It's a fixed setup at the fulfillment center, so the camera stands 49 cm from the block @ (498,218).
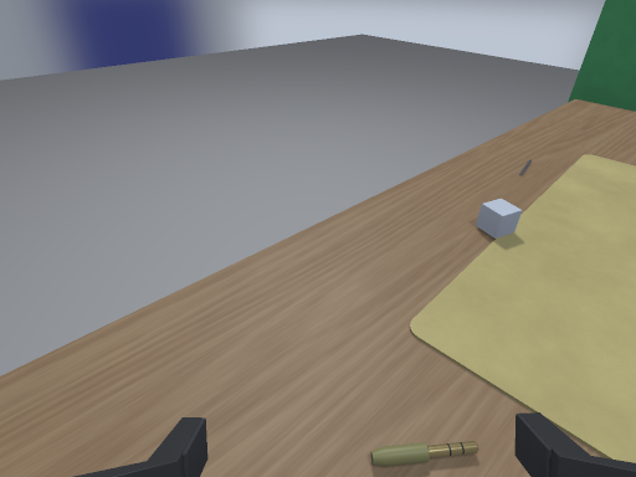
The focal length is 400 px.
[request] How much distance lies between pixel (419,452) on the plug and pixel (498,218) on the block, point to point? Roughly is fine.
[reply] I get 32 cm.
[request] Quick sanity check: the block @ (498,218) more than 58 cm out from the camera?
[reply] Nope.
